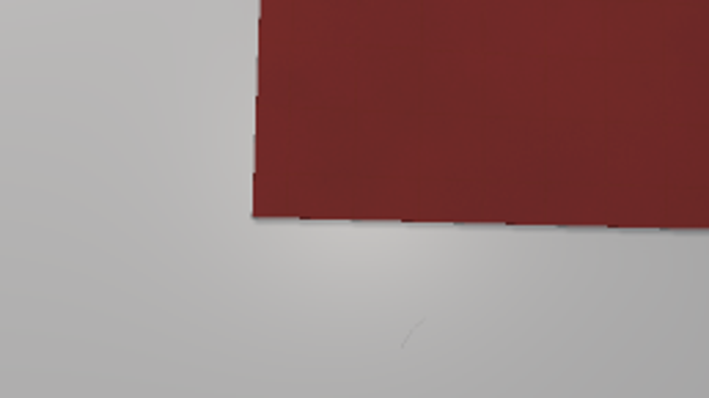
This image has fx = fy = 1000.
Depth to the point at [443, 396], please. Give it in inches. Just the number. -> 8.6
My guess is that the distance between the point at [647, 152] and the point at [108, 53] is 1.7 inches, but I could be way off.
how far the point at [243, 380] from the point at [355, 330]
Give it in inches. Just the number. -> 1
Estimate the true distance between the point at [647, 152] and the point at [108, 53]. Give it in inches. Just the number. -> 4.8
